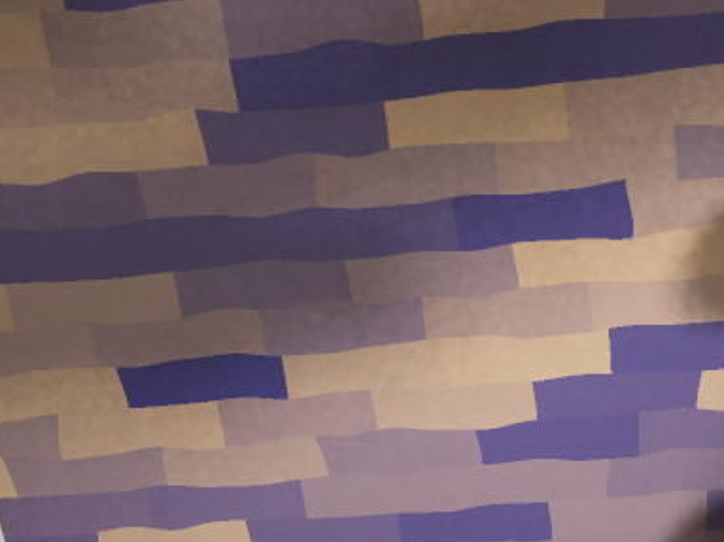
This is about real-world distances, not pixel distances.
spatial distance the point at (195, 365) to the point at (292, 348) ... 3.7 cm.
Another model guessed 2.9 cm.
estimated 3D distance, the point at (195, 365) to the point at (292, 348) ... 3.7 cm.
